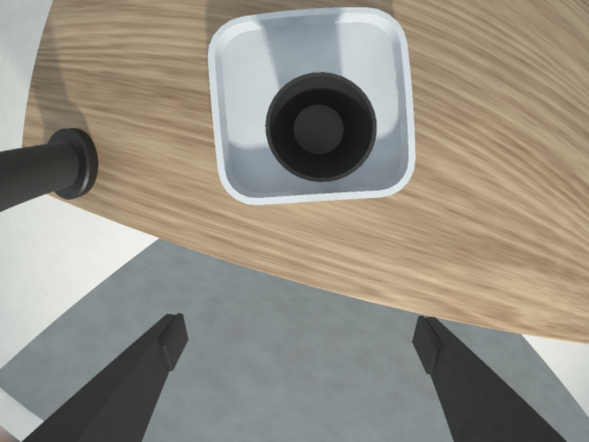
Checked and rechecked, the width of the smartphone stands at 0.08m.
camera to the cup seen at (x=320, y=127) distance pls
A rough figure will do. 0.28m
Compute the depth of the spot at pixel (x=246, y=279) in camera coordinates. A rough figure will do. 0.94m
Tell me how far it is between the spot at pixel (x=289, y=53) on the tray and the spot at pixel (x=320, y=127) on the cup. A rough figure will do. 0.08m
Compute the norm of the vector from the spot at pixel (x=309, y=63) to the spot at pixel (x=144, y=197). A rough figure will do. 0.23m
